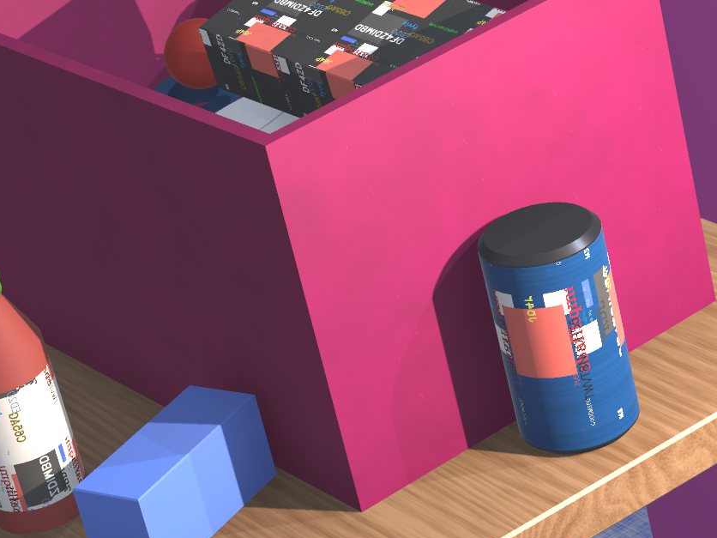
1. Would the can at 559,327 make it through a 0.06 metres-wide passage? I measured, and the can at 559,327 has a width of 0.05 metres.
yes
